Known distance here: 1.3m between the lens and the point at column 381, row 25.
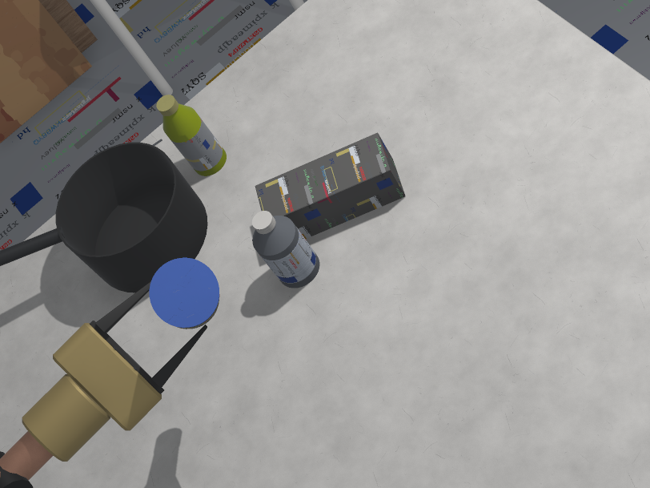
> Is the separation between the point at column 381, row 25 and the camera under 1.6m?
yes
